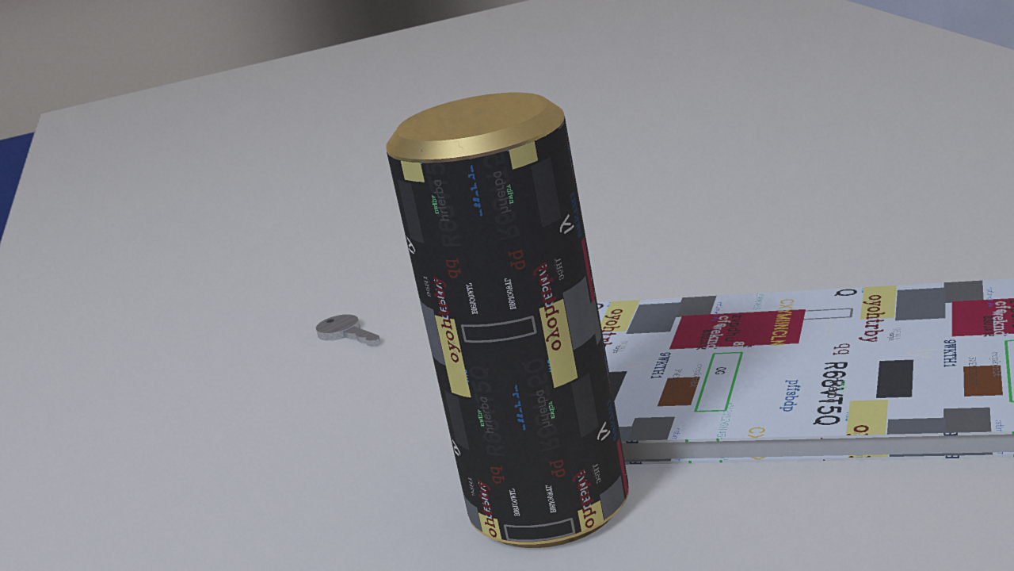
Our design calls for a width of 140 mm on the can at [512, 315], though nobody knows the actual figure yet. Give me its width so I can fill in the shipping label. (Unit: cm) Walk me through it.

Distance ~ 42.3 cm
Edge pixels: (428, 340), (597, 302)
Size in pixels = sqrt((597 - 428)**2 + (340 - 302)**2) = 173 px
Focal length ~ 1410 px
True size = distance * size in pixels / focal length = 42.3 * 173 / 1410 = 5.2 cm
